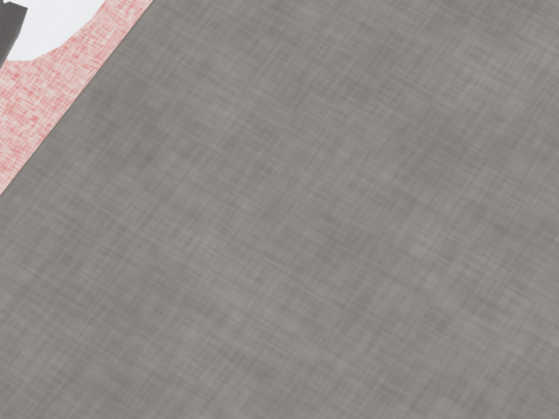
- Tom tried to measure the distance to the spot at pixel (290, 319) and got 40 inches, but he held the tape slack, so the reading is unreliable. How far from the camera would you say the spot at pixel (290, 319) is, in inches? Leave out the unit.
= 47.4
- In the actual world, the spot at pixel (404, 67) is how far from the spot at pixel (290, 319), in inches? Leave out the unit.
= 7
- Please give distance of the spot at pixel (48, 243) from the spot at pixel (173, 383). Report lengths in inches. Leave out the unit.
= 4.5
